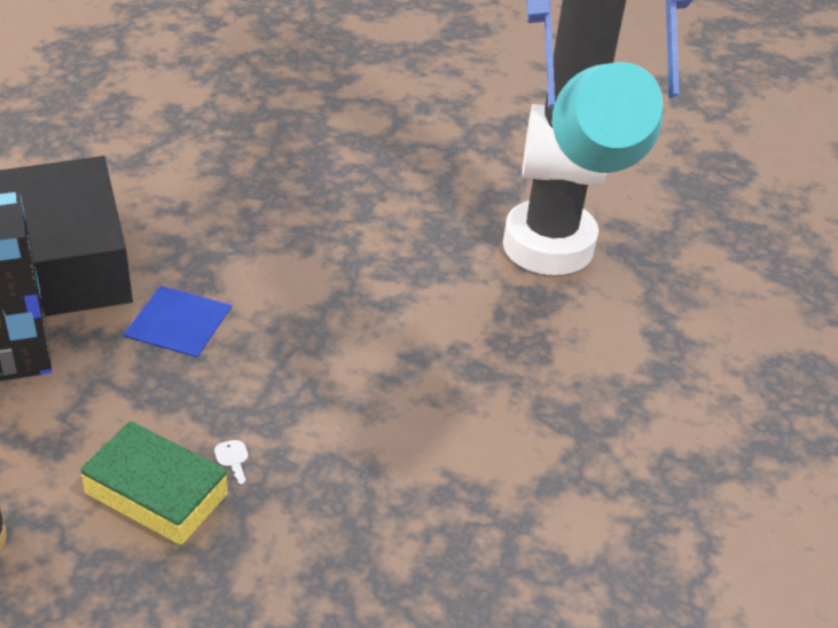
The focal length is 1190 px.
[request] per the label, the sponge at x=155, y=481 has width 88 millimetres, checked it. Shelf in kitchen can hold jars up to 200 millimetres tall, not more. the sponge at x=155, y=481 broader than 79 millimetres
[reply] yes
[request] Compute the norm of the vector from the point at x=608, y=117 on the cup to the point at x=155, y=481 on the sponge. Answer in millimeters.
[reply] 569
